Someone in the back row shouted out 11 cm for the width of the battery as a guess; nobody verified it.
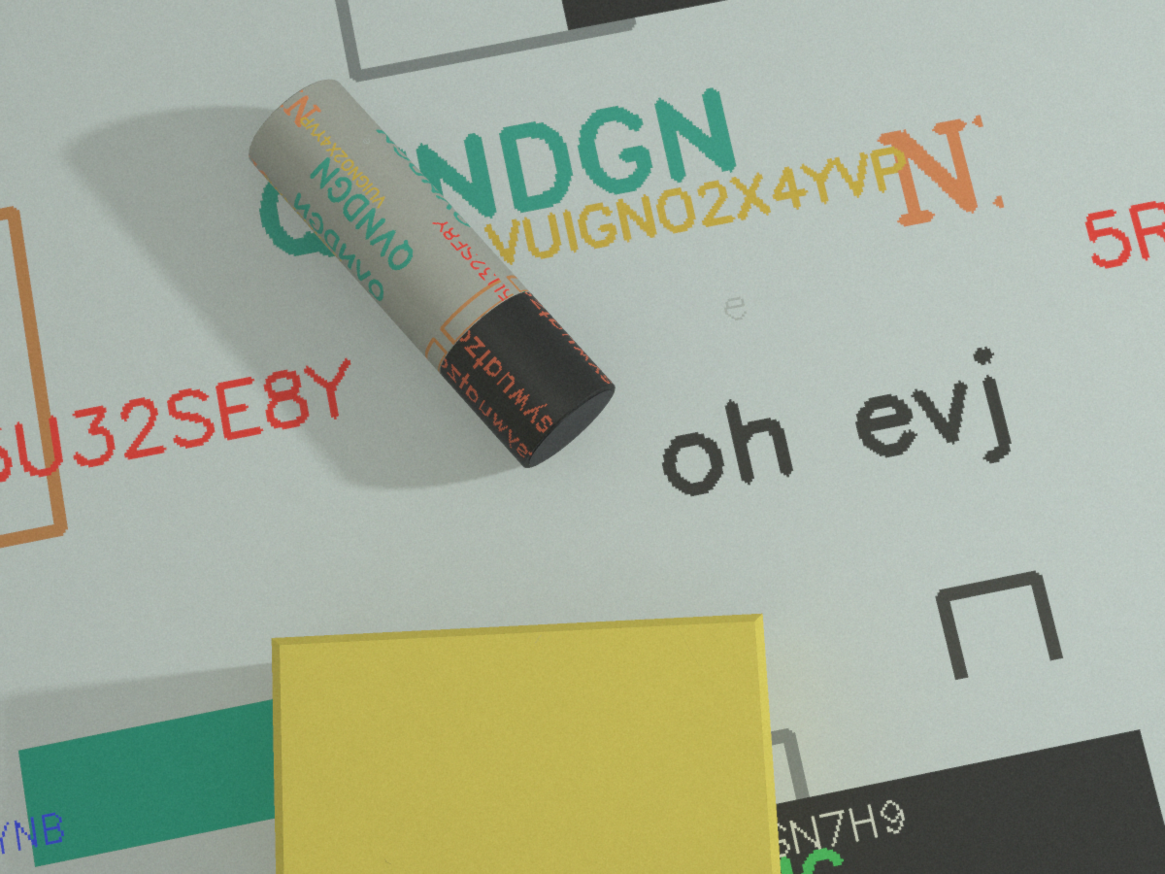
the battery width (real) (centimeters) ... 2
